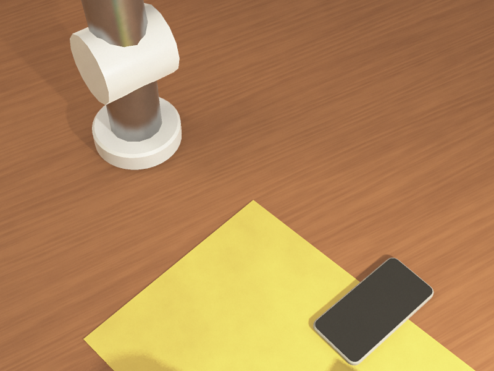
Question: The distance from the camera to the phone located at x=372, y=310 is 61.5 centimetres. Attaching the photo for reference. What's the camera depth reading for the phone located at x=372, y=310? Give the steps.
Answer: Depth ≈ 61.5 cm (given)
Answer: 61.5 cm
